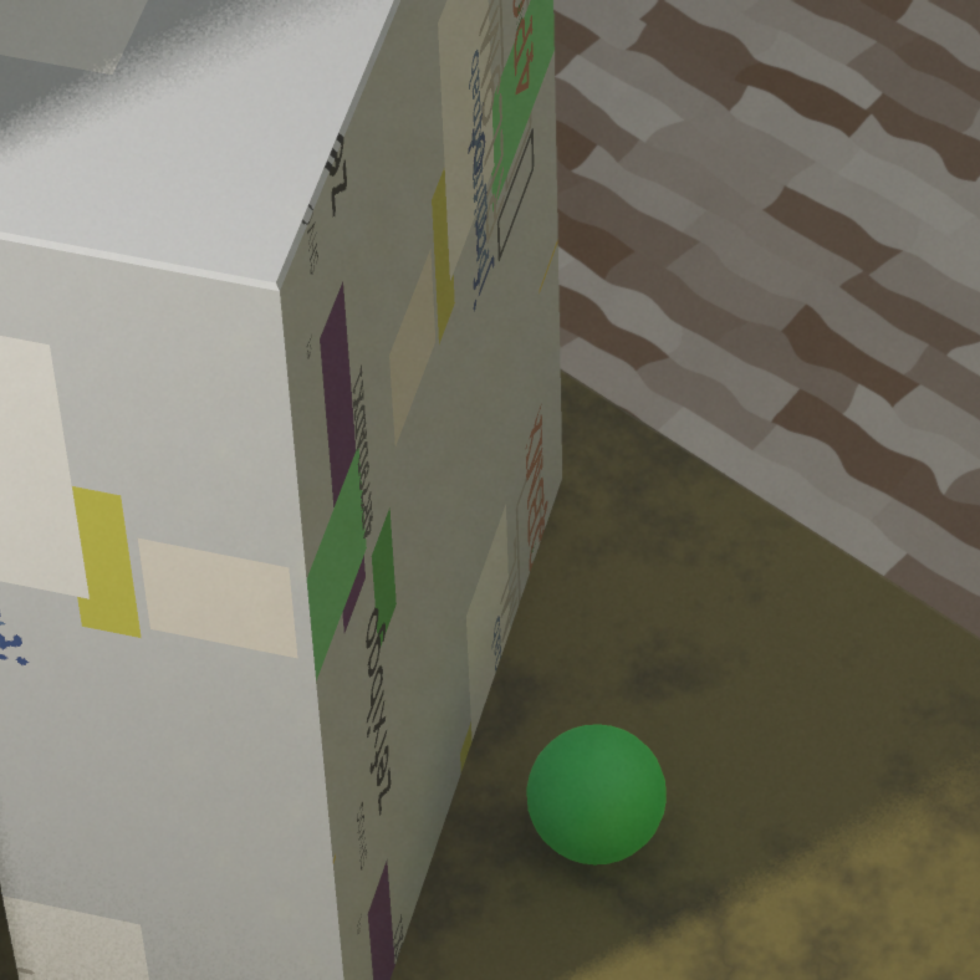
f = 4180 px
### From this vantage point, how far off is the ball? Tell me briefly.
Measured from the camera, the ball is 808 mm away.

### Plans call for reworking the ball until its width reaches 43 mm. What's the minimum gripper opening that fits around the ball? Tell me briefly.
In reality, the ball is 27 mm wide.

